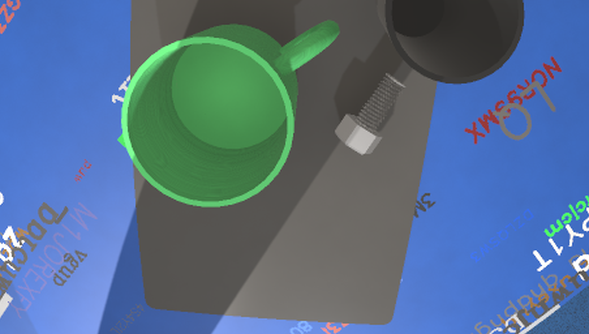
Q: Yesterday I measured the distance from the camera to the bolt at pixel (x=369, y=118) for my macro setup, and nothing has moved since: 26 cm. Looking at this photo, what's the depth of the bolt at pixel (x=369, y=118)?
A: 26 cm
